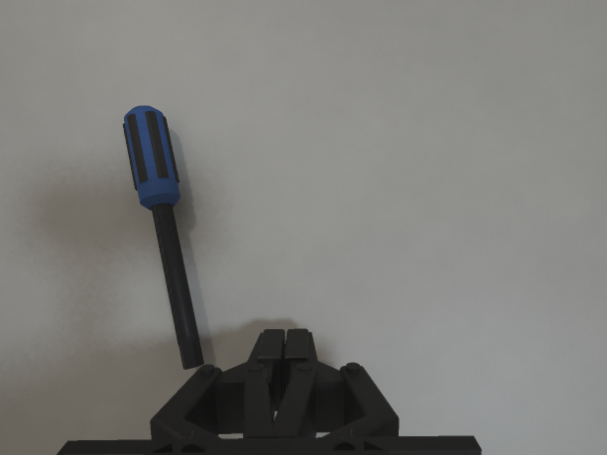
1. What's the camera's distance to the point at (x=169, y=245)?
7.2 in
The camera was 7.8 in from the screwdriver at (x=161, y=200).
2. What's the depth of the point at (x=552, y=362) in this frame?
7.6 in
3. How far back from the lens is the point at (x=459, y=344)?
7.7 in
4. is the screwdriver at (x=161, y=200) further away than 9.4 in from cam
No
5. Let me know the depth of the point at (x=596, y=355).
7.6 in
